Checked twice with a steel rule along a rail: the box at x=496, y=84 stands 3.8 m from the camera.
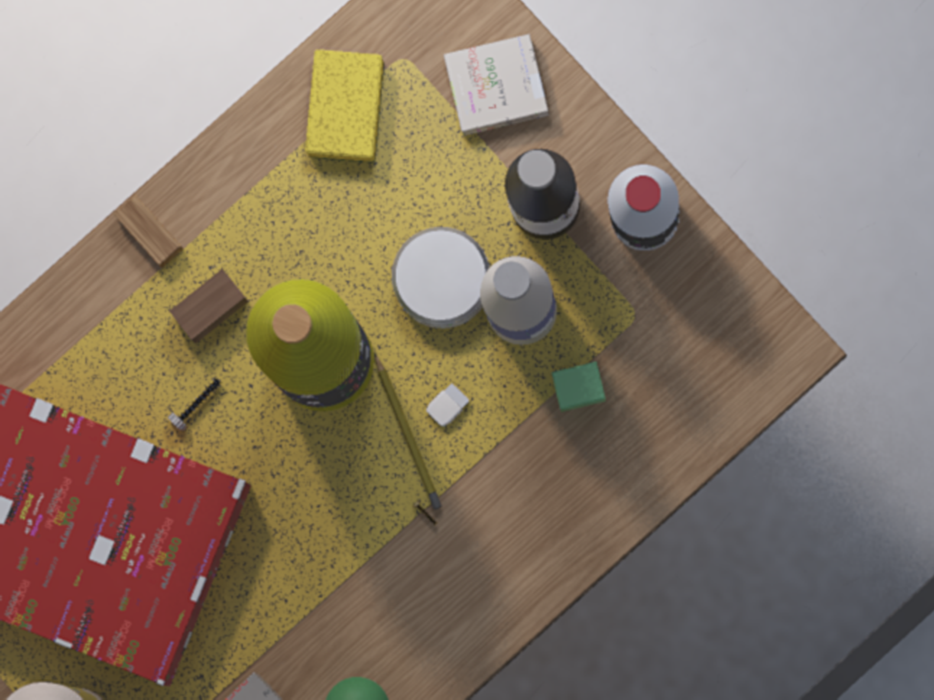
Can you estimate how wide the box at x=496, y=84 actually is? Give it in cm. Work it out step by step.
Distance from the camera: about 380.0 cm (as stated)
Edge pixels: (453, 95), (539, 74)
Span in pixels = sqrt((539 - 453)^2 + (95 - 74)^2) = 89 px
Focal length: about 4390 px
Real span = distance from the camera * span in pixels / focal length = 380.0 * 89 / 4390 = 7.7 cm
